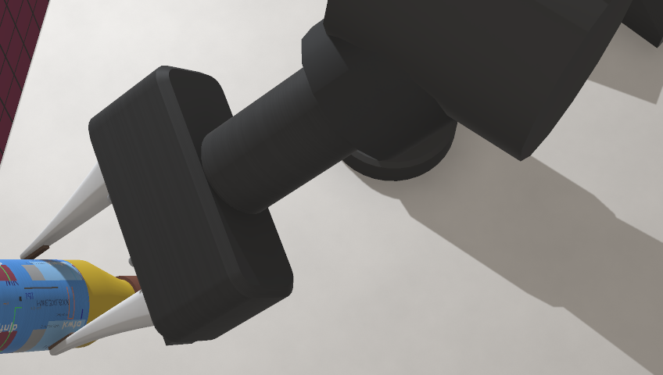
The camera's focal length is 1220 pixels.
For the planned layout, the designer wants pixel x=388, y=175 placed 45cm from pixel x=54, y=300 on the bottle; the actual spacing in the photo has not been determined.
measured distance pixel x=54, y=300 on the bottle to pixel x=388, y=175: 49cm
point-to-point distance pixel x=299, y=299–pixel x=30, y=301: 45cm
